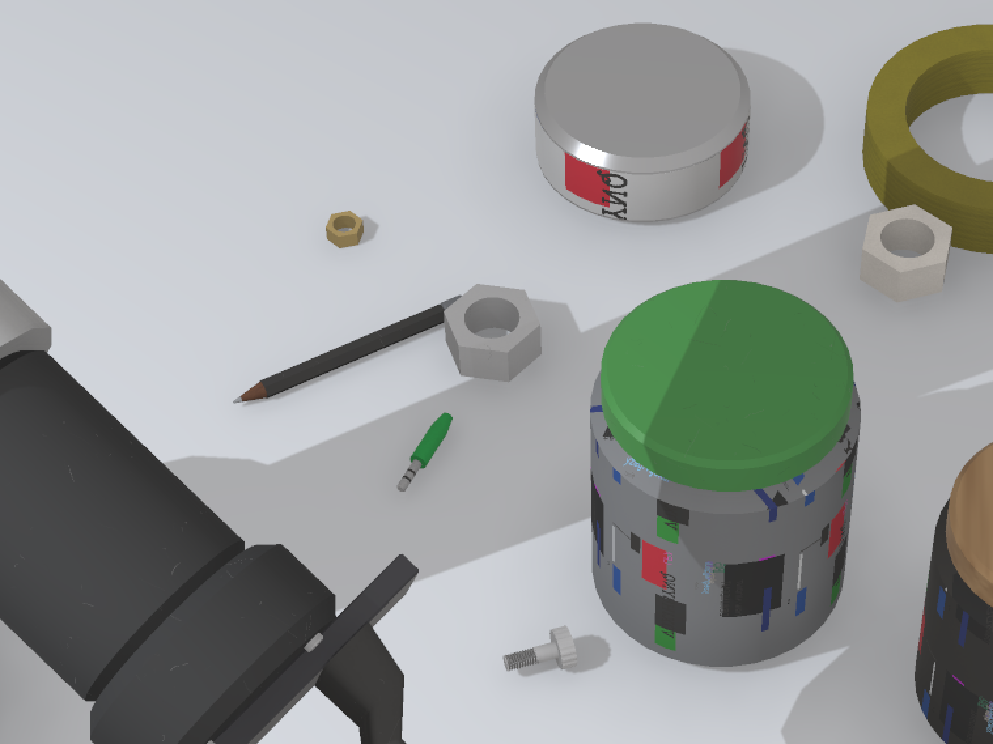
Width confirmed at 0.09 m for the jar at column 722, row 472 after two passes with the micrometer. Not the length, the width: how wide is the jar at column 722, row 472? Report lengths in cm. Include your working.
True size ~ 9.0 cm, as given
No estimate is needed, so the answer is 9.0 cm.
